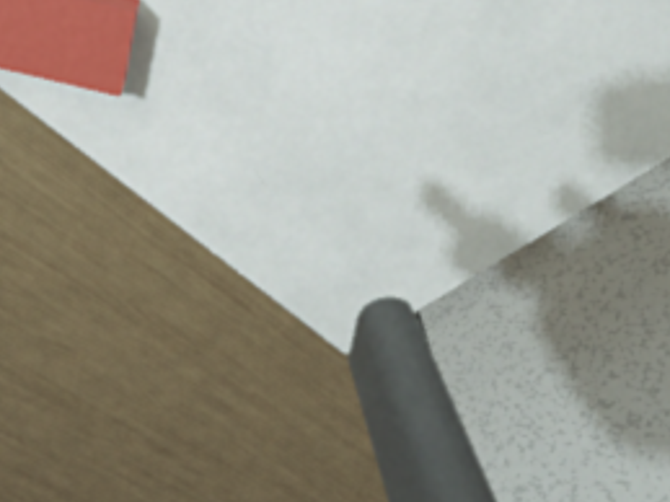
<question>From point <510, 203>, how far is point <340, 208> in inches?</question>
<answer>Around 3.9 in</answer>
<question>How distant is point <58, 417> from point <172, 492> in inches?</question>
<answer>Around 19.6 in</answer>
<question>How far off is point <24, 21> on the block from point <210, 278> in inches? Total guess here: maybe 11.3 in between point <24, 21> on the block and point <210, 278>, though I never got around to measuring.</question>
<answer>Around 50.5 in</answer>
